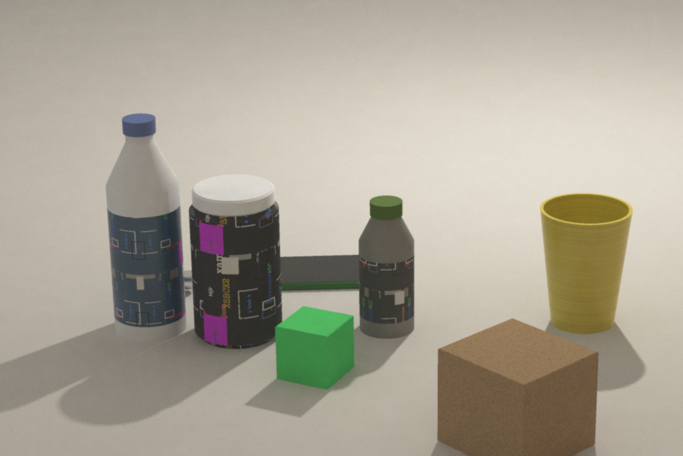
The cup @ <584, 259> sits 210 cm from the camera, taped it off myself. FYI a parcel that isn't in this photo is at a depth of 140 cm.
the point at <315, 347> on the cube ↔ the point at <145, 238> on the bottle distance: 25 cm
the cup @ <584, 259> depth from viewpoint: 210 cm
